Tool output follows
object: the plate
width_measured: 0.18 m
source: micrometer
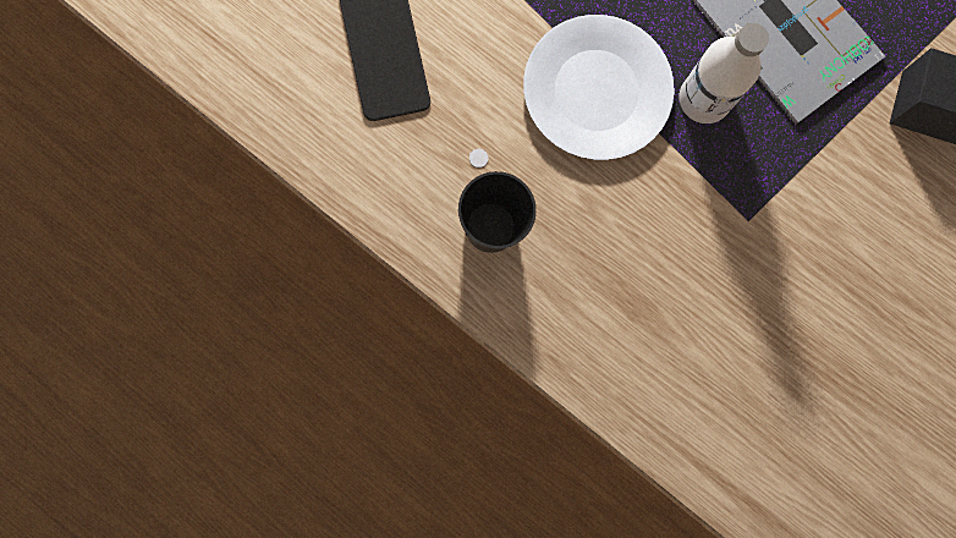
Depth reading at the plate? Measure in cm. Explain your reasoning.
True span = 18.0 cm (your figure)
Endpoints: (523, 86), (672, 86)
Span in pixels = 672 − 523 = 149 px
Focal length ≈ 1450 px
Distance = focal length × true span ÷ span in pixels = 1450 × 18.0 ÷ 149 = 175.2 cm
